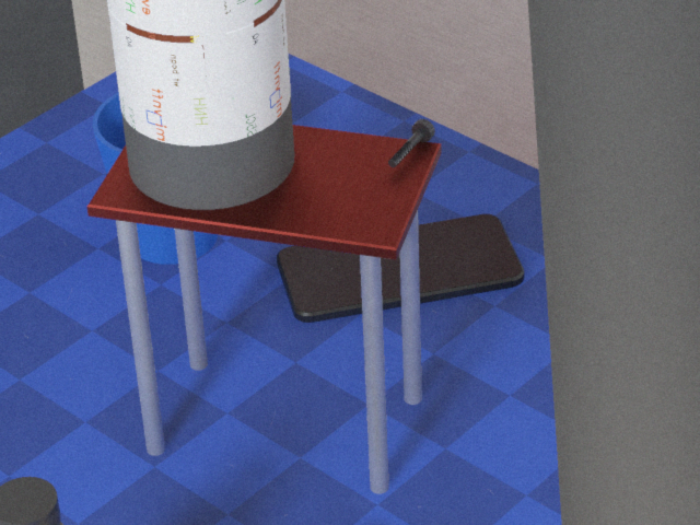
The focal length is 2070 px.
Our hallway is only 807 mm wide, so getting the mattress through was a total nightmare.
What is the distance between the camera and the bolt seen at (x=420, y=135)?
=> 1093 mm.
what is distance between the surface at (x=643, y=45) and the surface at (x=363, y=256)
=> 540 mm.
